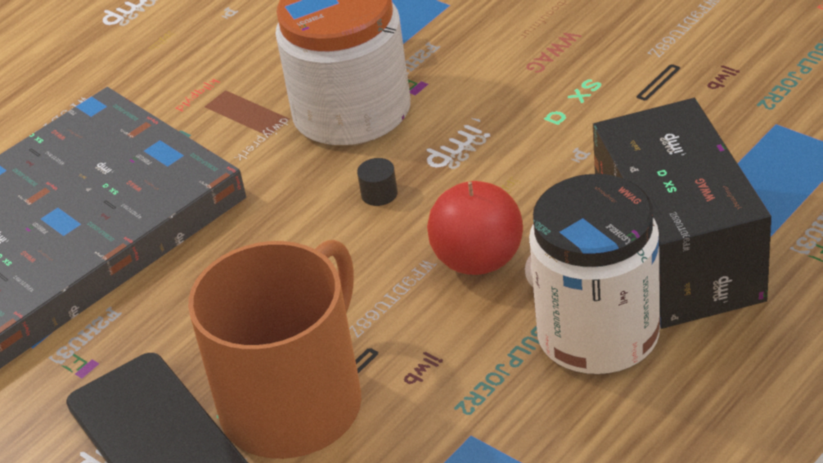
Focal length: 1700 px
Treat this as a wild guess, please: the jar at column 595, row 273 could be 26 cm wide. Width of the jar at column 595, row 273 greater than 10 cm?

no

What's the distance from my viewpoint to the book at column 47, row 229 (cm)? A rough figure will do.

around 119 cm

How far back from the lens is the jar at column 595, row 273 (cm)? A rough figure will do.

around 99 cm

